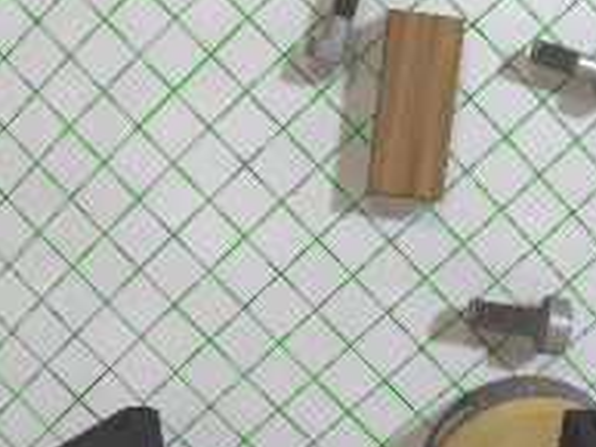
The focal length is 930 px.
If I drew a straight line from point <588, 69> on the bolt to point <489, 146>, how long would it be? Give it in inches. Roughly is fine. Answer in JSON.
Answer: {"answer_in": 2}
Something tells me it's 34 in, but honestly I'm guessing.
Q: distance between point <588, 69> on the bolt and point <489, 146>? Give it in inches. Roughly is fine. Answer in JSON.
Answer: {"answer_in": 2}
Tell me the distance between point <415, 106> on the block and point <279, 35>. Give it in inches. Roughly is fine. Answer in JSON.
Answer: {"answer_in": 2}
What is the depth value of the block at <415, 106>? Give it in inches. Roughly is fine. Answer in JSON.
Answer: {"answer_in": 13}
